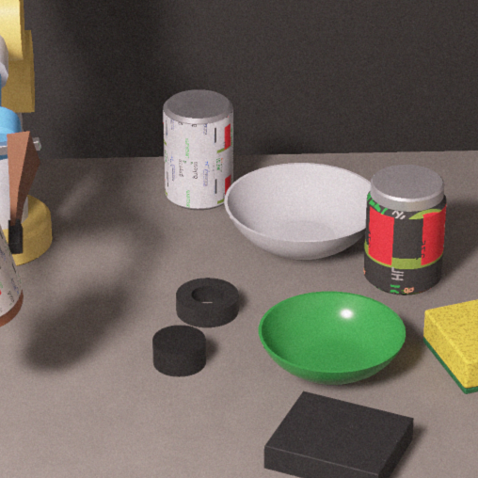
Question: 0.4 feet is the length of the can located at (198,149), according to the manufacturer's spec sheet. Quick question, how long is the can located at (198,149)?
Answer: 0.4 feet.

